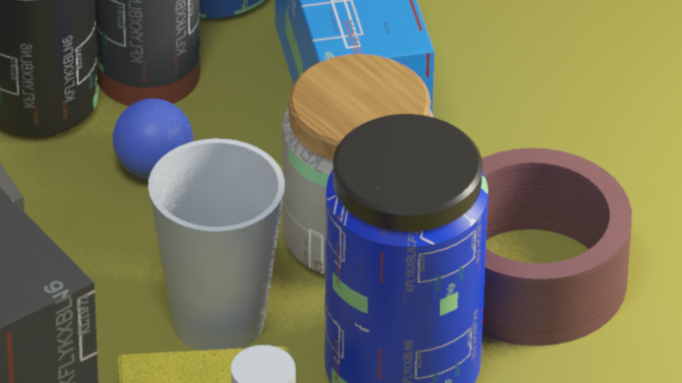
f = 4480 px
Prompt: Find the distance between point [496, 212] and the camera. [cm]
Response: It's about 235 centimetres away.

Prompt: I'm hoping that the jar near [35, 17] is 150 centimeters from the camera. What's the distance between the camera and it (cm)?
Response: Approximately 235 centimetres.

